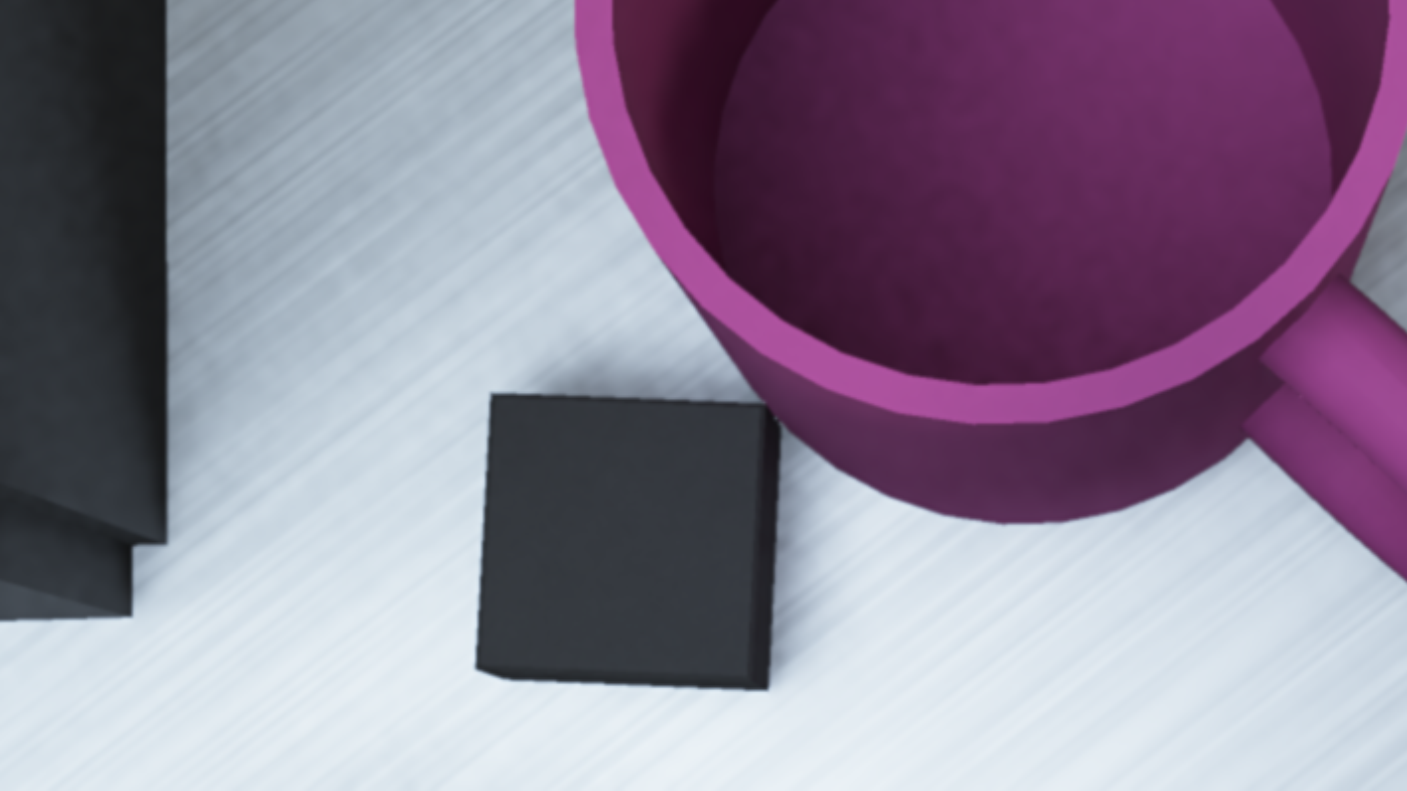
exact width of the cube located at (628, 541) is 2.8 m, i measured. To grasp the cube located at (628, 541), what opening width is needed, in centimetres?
Roughly 2.8 centimetres. The 2.8 m figure must have the wrong number or unit.
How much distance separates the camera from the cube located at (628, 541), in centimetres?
49.9 centimetres, roughly.
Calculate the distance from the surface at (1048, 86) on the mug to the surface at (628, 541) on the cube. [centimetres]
I get 6.5 centimetres.
